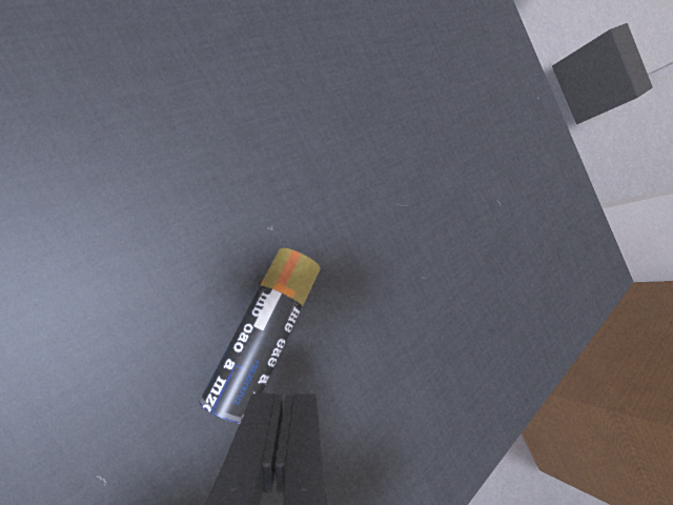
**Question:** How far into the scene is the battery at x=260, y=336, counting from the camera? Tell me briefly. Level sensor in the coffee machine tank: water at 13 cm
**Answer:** About 12.7 cm.

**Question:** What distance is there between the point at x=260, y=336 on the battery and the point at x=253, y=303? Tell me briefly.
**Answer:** About 1.5 cm.

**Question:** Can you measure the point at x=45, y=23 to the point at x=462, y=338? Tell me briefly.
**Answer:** approx 25.2 cm

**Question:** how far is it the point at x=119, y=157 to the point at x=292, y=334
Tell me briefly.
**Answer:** My estimate is 10.6 cm.

